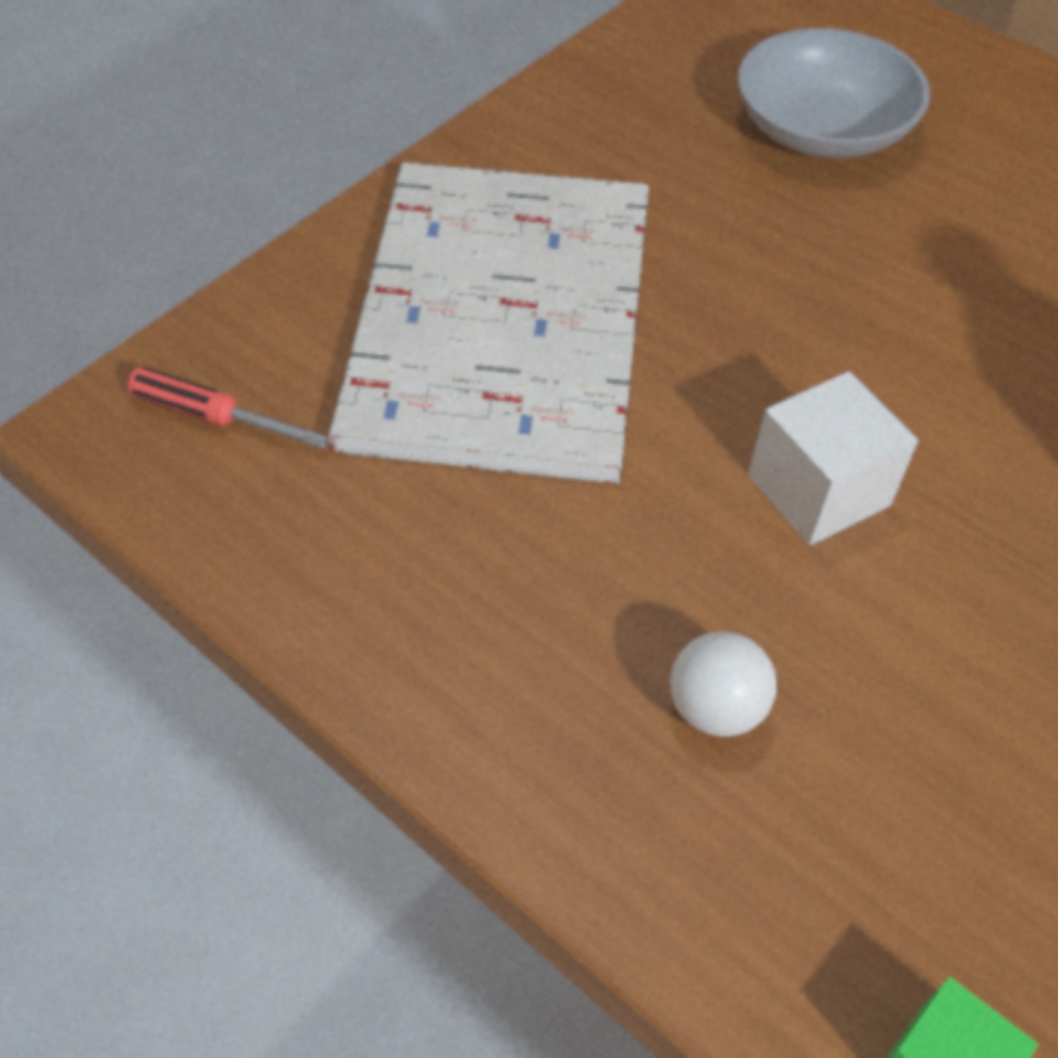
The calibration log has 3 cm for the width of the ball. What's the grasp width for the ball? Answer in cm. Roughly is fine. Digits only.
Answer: 3
